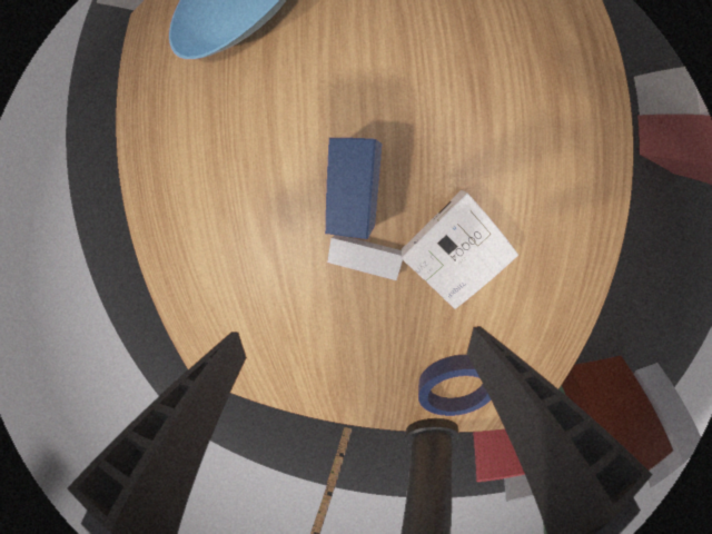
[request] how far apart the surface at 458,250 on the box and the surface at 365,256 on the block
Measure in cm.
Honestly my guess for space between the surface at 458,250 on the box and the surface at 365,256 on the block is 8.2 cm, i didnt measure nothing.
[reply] 7.9 cm
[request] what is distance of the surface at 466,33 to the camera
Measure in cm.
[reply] 11.6 cm
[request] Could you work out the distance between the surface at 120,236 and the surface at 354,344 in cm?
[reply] 246.7 cm
